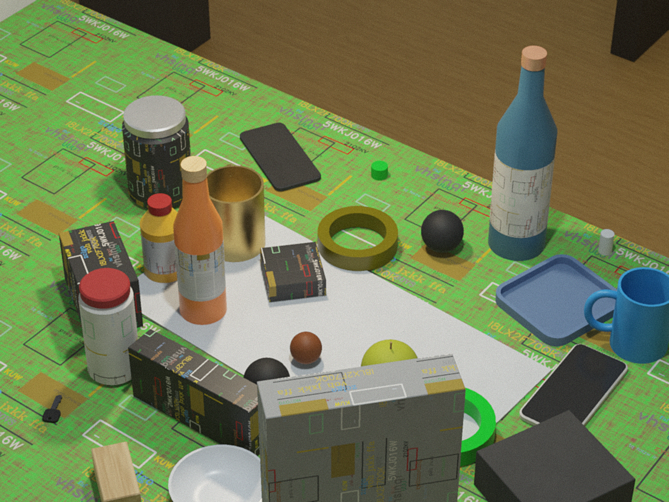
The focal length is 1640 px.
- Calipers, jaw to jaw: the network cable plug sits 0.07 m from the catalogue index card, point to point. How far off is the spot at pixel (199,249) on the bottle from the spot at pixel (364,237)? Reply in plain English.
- Straight-line distance, the spot at pixel (199,249) on the bottle to the spot at pixel (364,237): 0.3 m.
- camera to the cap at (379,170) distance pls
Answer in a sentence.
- The cap at (379,170) has a depth from the camera of 2.28 m.
